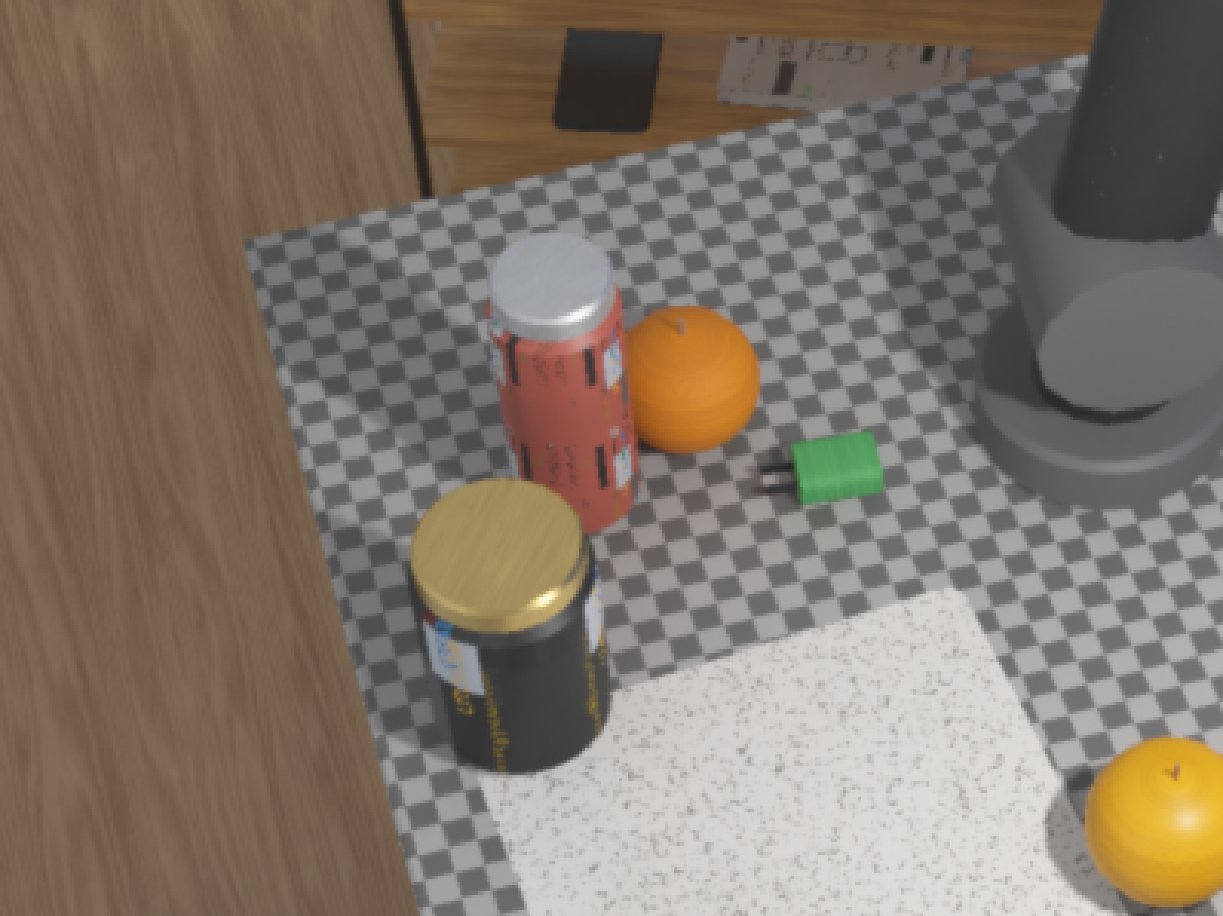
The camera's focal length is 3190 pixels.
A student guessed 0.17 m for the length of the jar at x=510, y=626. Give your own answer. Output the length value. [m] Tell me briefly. The span of the jar at x=510, y=626 along its longest direction is 0.14 m.
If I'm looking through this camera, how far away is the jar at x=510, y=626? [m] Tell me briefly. The range from the camera to the jar at x=510, y=626 is 1.33 m.
